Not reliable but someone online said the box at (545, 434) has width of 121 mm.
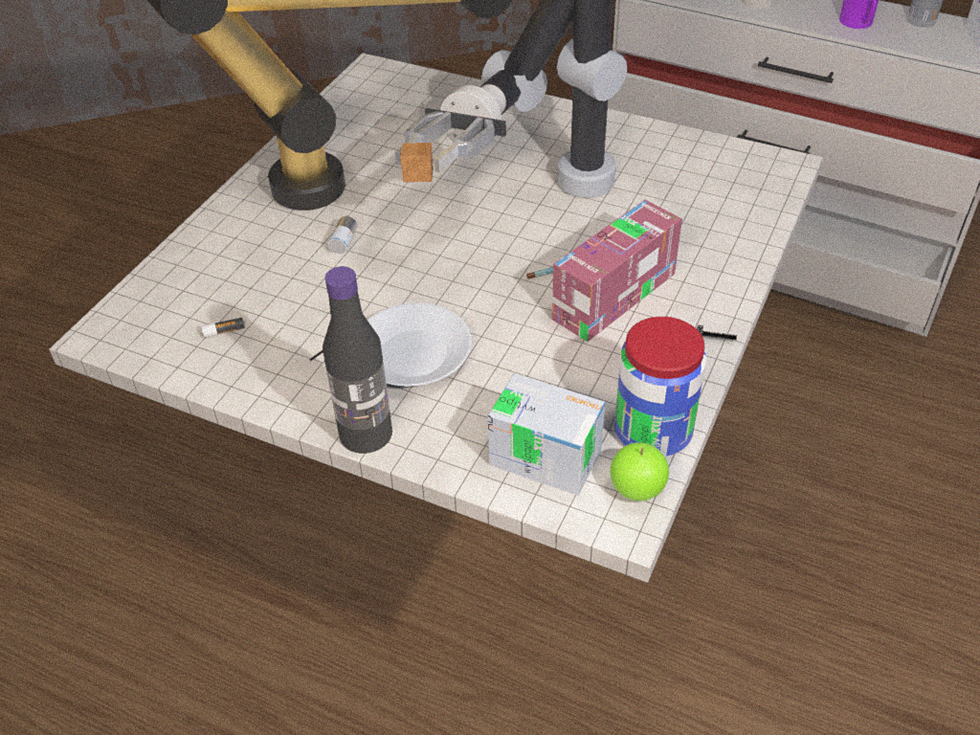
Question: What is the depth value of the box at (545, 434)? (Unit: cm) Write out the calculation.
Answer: Actual size ~ 13.0 cm
Endpoints: (488, 414), (600, 451)
Apparent size = sqrt((600 - 488)**2 + (451 - 414)**2) = 118 px
Focal length ~ 1050 px
Depth = focal length * actual size / apparent size = 1050 * 13.0 / 118 = 115.7 cm
